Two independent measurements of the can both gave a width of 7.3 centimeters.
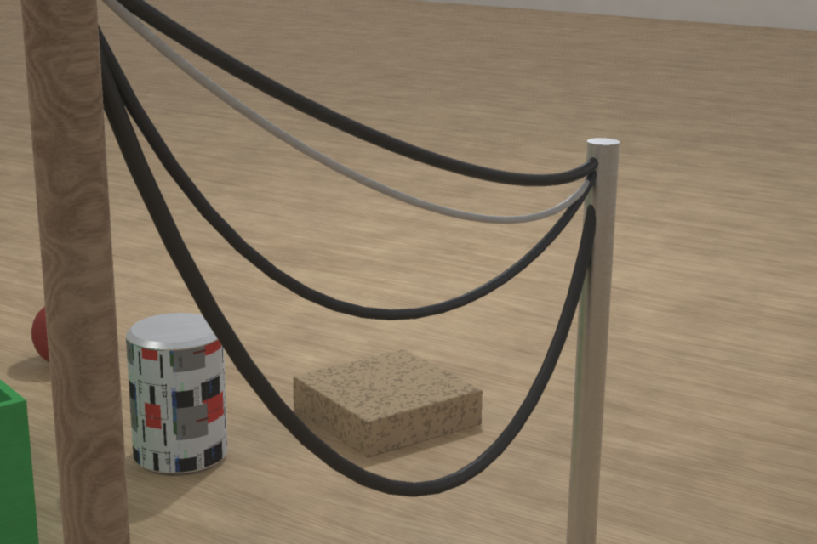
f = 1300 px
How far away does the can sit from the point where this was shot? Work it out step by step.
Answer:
Physical span ≈ 7.3 cm (from the question)
Opposite edges: (129, 397), (225, 391)
Span in the image = sqrt((225 - 129)^2 + (397 - 391)^2) = 96 px
Depth = focal length * physical span / span in the image = 1300 * 7.3 / 96 = 98.9 cm
